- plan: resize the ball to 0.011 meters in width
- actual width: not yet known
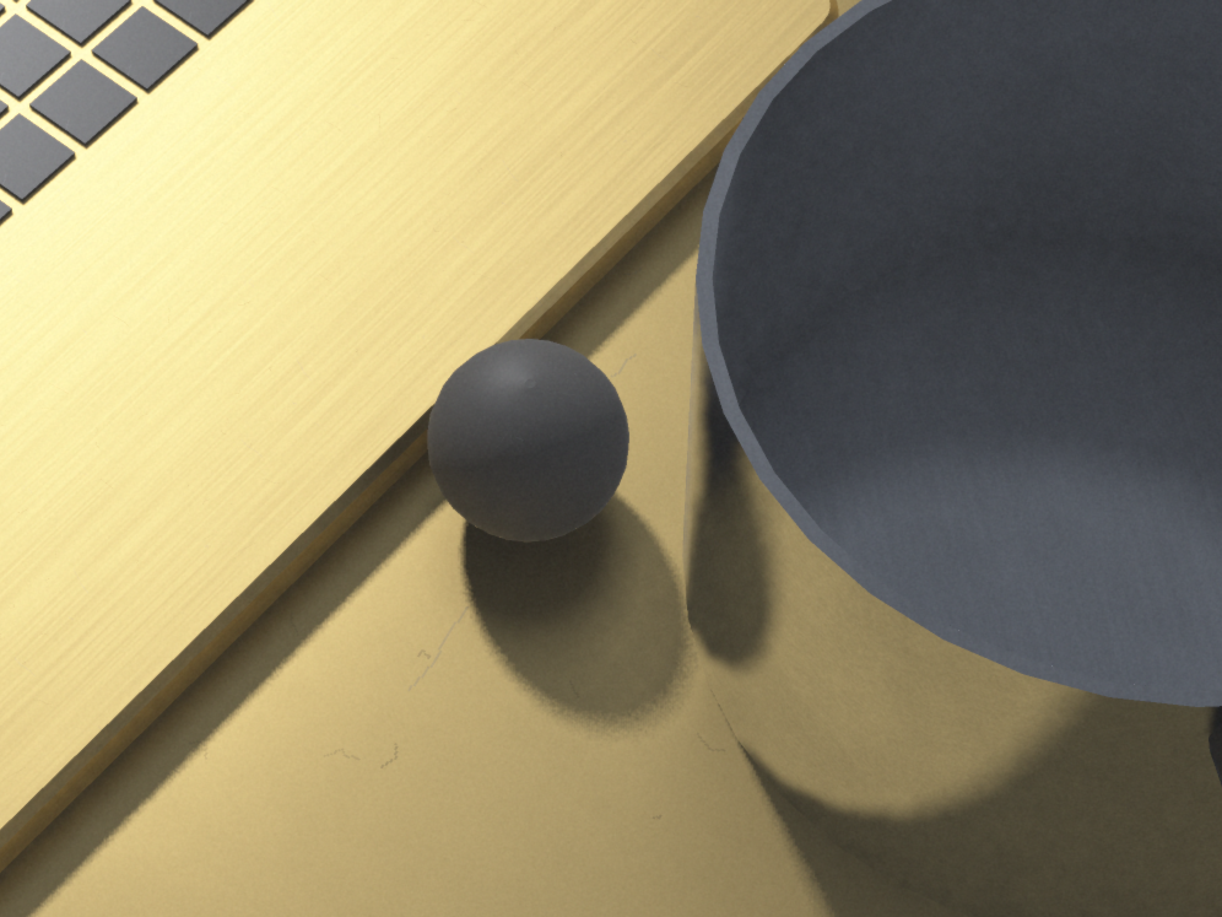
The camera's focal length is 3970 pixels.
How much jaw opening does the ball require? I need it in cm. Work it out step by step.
Depth ≈ 77.3 cm
Opposite edges: (435, 479), (619, 401)
Size in pixels = √((619 − 435)² + (479 − 401)²) = 200 px
Actual size = depth × size in pixels / focal length = 77.3 × 200 / 3970 = 3.9 cm
